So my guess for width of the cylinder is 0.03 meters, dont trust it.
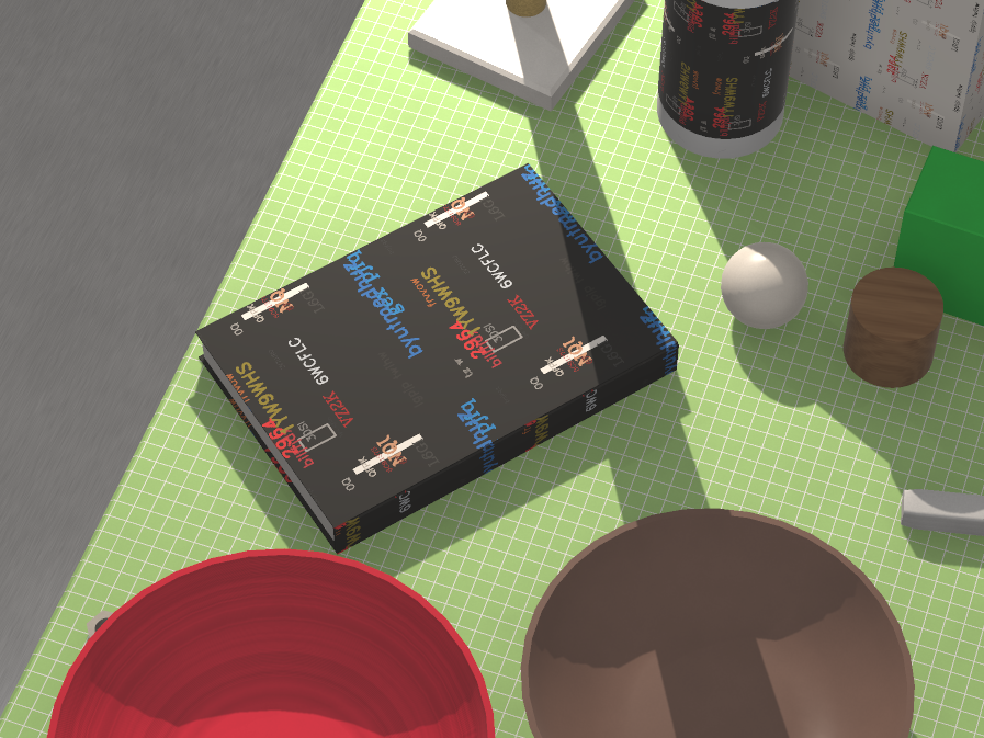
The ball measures 0.04 meters across.
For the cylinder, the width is 0.04 meters.
